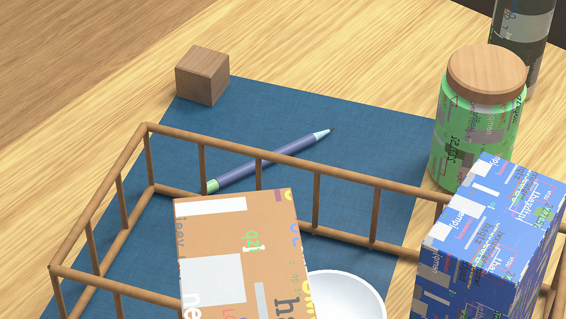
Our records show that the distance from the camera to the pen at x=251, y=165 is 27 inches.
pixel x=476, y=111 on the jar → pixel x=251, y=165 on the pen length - 6.4 inches
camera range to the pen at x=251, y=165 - 27 inches
